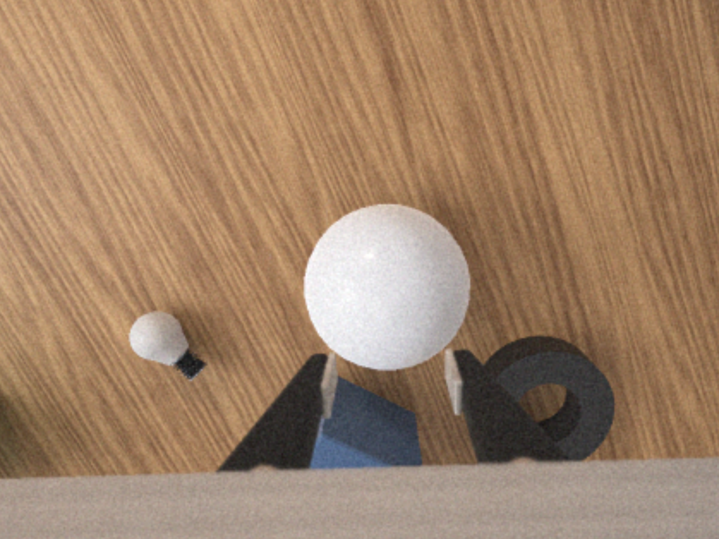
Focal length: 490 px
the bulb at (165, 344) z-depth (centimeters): 22.6
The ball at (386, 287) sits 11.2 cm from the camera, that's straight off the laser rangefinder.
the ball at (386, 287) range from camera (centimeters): 11.2
